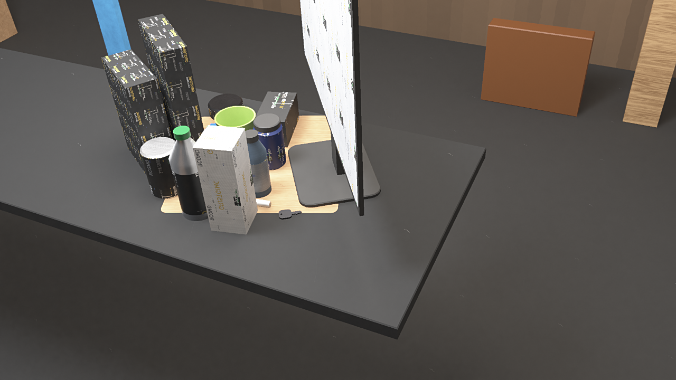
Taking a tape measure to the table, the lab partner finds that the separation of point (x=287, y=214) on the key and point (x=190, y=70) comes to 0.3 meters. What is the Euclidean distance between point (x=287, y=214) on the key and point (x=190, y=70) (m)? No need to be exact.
0.3
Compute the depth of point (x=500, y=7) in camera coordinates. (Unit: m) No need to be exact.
3
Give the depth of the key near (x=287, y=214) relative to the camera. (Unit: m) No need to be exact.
1.1
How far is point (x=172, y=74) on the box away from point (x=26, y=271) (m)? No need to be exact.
1.3
